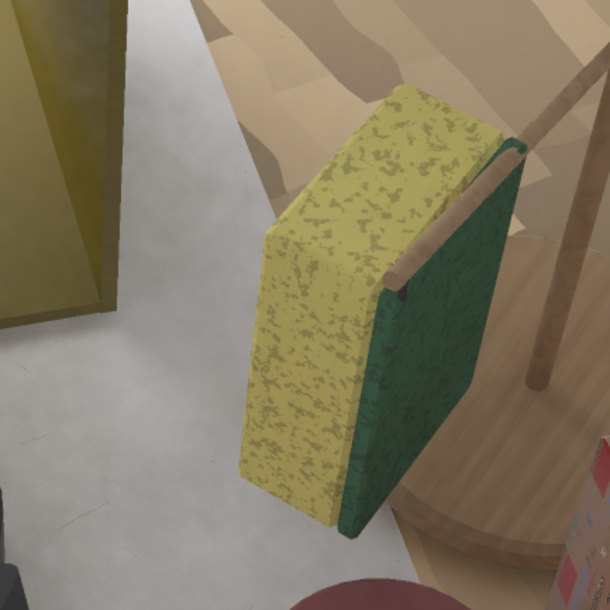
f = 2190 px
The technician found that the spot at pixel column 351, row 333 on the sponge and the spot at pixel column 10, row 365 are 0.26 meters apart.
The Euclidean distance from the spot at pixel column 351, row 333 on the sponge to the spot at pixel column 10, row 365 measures 0.26 meters.
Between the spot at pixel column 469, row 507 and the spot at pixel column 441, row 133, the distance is 0.21 meters.
